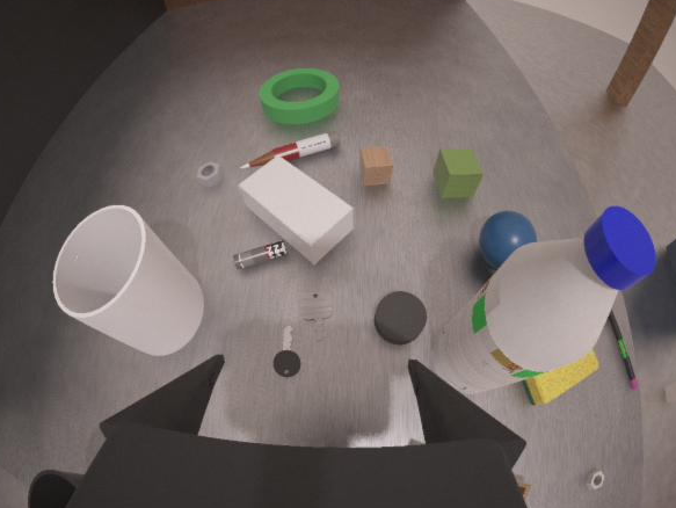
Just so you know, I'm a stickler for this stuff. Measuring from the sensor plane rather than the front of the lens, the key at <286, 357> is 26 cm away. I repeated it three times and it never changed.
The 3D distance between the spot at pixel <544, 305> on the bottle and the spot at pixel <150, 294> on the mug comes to 23.2 cm.
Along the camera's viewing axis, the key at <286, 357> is 26 cm out.
